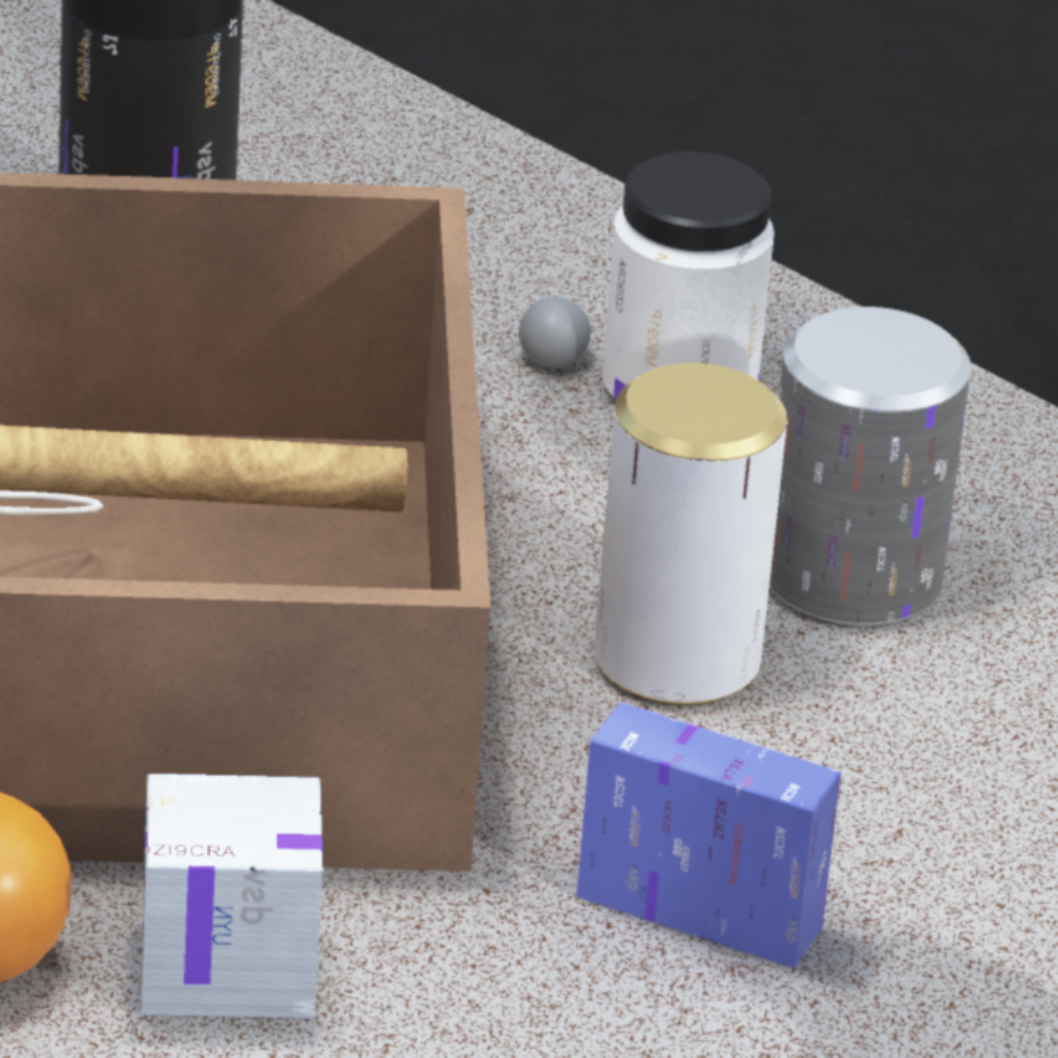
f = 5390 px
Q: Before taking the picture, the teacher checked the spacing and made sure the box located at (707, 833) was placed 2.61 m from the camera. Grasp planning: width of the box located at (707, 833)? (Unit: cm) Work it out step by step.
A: Depth ≈ 261.0 cm (from the question)
Opposite edges: (584, 796), (827, 872)
Size in pixels = √((827 - 584)² + (872 - 796)²) = 255 px
Actual size = depth × size in pixels / focal length = 261.0 × 255 / 5390 = 12.3 cm
